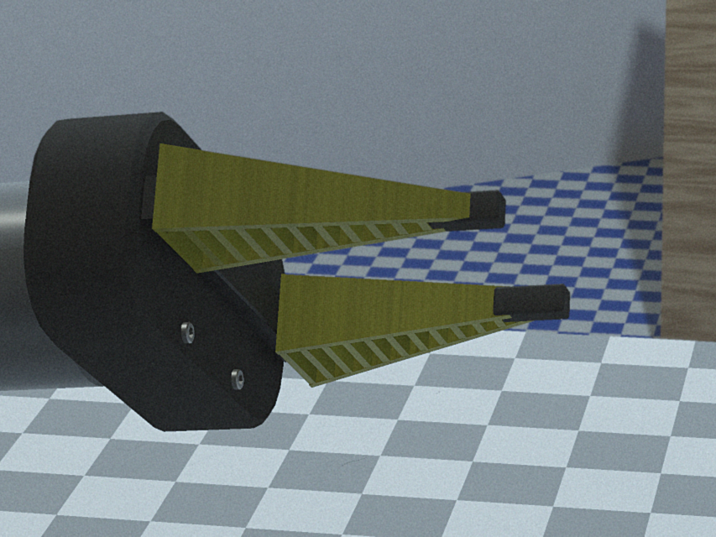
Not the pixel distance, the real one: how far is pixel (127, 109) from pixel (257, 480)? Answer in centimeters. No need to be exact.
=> approximately 263 cm
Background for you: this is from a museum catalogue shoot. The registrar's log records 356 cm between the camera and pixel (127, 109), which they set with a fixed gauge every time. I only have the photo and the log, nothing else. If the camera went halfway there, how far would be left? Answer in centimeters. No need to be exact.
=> 178 cm
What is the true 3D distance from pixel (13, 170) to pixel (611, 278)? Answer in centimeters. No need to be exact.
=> approximately 73 cm
